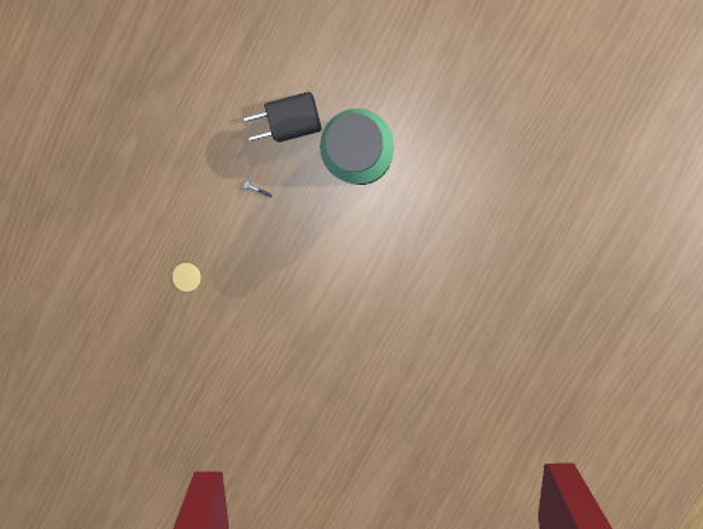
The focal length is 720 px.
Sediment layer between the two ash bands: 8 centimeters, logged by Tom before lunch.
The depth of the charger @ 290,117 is 45.4 centimeters.
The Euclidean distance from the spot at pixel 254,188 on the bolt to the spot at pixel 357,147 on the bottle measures 12.2 centimeters.
